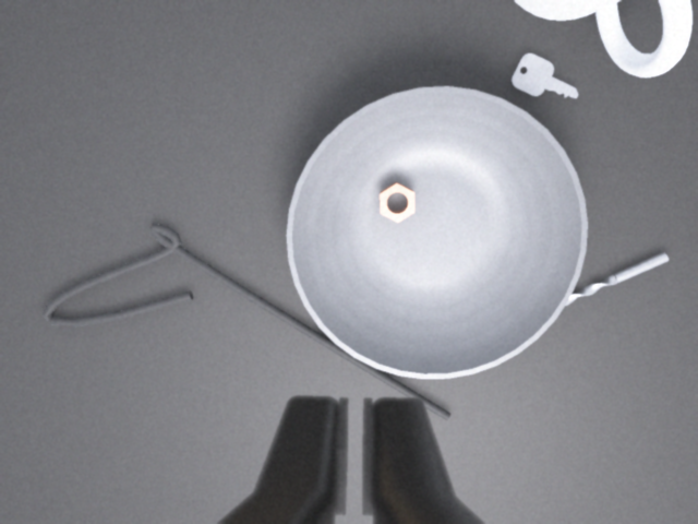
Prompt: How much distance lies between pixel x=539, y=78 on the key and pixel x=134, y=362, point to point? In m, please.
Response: 0.302

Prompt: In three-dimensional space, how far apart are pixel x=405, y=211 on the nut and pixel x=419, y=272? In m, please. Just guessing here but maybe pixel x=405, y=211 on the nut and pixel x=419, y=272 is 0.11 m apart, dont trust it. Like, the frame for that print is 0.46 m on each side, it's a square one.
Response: 0.042

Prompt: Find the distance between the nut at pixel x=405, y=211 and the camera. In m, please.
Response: 0.322

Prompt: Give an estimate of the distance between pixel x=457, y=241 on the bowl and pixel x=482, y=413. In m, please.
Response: 0.117

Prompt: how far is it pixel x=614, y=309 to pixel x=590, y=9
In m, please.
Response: 0.174

